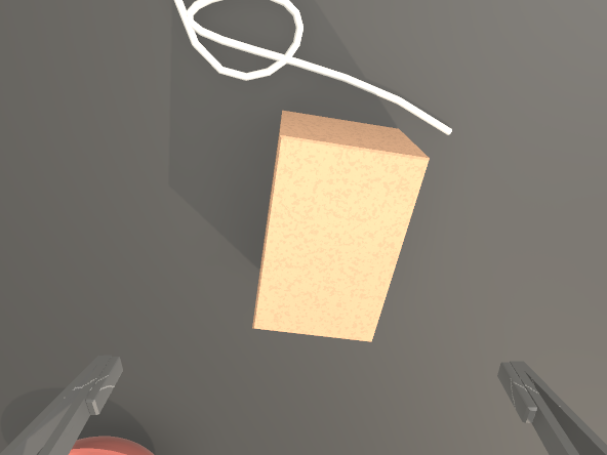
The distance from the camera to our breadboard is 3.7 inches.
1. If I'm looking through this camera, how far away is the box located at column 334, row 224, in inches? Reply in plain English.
5.8 inches from the camera.
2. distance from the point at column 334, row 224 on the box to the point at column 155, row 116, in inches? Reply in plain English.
Approximately 3.7 inches.
